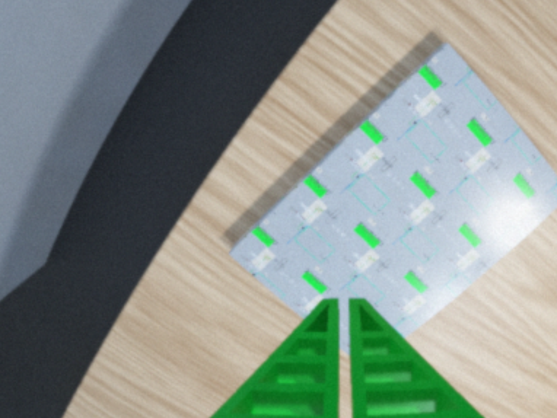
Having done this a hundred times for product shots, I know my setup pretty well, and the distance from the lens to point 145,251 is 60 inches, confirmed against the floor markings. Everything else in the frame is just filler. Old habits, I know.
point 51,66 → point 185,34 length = 21.4 inches
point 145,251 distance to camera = 60 inches
